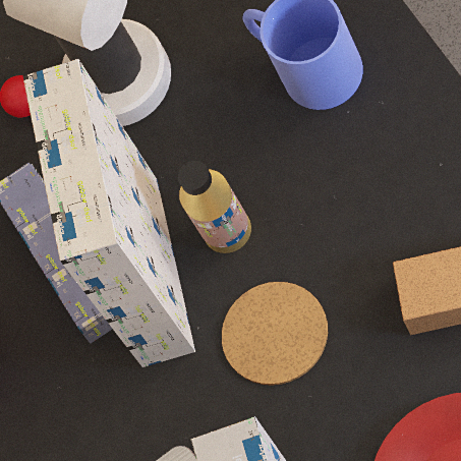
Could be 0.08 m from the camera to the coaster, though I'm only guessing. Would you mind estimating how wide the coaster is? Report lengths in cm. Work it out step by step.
Depth ≈ 275.1 cm
Edge pixels: (222, 333), (327, 333)
Apparent span = 327 - 222 = 105 px
Focal length ≈ 2860 px
Real span = depth * apparent span / focal length = 275.1 * 105 / 2860 = 10.1 cm
